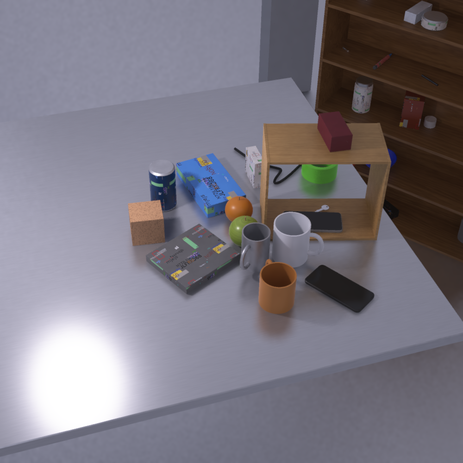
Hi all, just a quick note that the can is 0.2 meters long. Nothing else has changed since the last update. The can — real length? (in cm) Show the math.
Real size = 20.0 cm (given)
Answer: 20.0 cm
